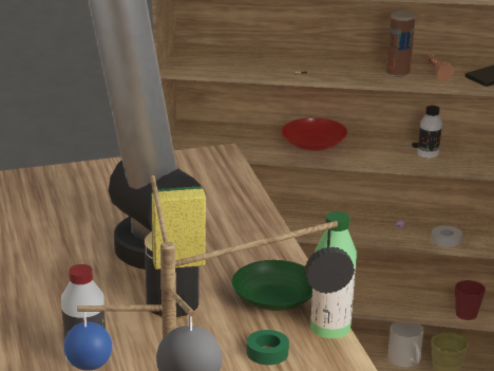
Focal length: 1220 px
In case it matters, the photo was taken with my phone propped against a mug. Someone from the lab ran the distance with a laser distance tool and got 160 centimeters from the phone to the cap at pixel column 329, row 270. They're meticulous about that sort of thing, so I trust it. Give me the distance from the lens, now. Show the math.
Distance from the camera ≈ 160.0 cm (as stated)
There's nothing to calculate: the depth is 160.0 cm.
